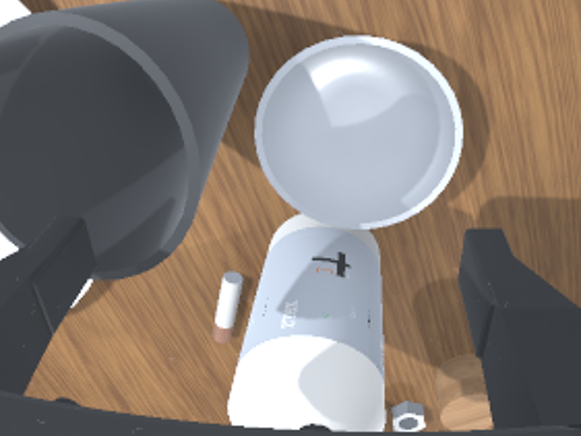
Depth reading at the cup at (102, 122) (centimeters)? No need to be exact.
19 centimeters.
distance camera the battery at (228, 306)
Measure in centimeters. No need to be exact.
27 centimeters.
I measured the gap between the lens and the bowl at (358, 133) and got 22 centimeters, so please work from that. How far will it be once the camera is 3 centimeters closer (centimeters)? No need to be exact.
19 centimeters.
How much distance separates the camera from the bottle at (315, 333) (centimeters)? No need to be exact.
17 centimeters.
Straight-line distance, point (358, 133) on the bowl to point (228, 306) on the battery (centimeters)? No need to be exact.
11 centimeters.
